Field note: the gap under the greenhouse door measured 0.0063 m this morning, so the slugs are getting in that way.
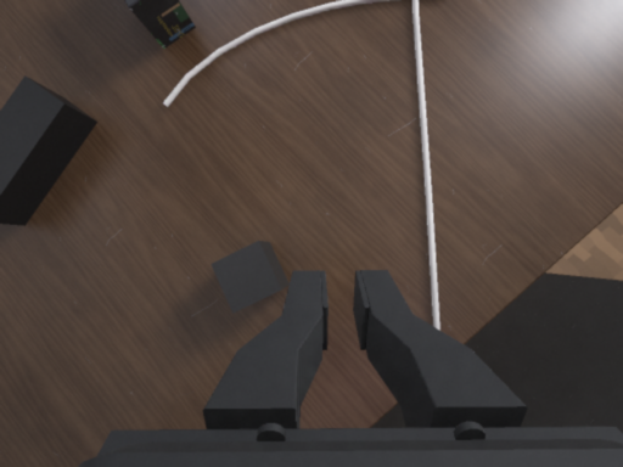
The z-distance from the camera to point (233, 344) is 0.285 m.
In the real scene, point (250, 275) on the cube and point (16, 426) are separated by 0.269 m, point to point.
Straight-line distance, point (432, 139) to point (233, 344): 0.248 m.
